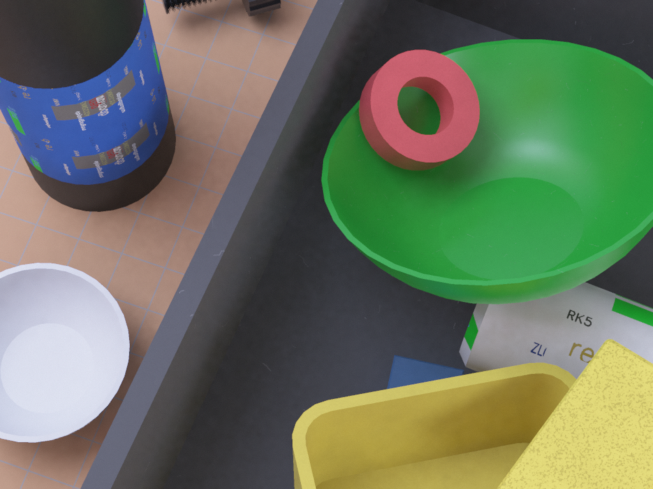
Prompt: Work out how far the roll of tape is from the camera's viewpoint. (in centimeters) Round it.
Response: 77 centimeters.

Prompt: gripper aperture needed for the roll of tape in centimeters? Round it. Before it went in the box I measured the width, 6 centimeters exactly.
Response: 6 centimeters.

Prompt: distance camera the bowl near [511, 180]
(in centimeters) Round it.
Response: 74 centimeters.

